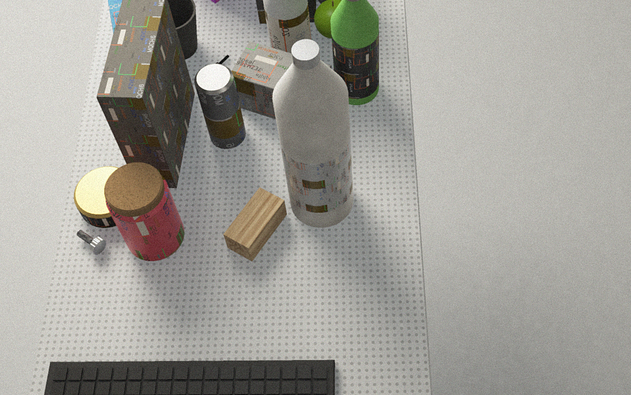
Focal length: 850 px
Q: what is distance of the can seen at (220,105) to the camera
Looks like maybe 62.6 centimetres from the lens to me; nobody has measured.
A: 114.4 centimetres
